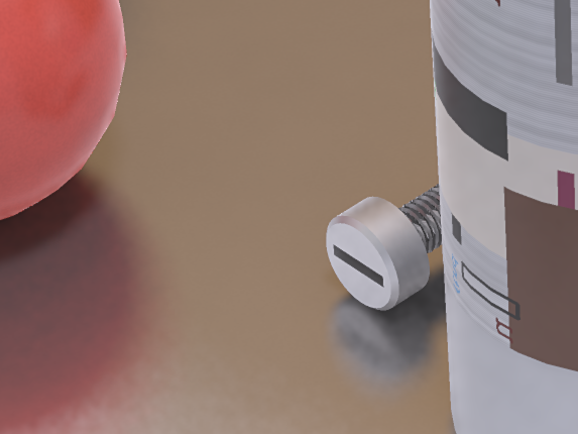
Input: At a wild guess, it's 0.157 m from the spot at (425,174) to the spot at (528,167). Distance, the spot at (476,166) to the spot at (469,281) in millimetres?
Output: about 31mm
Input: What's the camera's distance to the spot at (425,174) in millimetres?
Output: about 839mm
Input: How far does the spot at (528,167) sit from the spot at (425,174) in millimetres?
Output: about 142mm
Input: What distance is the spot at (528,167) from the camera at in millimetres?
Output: about 697mm
